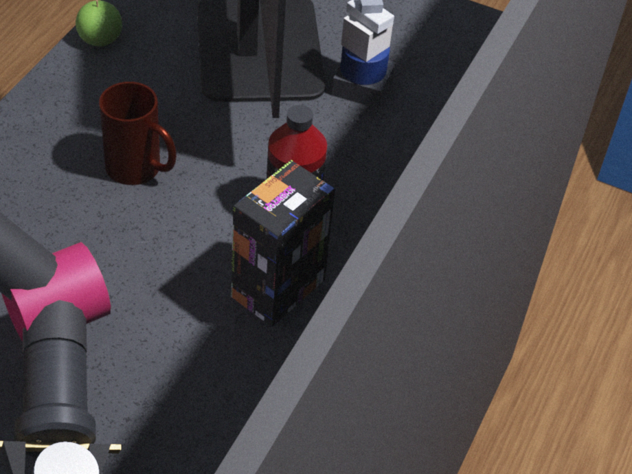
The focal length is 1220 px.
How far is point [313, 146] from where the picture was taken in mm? ~1421 millimetres
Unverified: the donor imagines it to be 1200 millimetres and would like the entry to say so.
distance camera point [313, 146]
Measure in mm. ~1421 millimetres
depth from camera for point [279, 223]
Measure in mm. ~1294 millimetres
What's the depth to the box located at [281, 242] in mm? ~1297 millimetres
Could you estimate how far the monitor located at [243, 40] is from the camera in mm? ~1670 millimetres
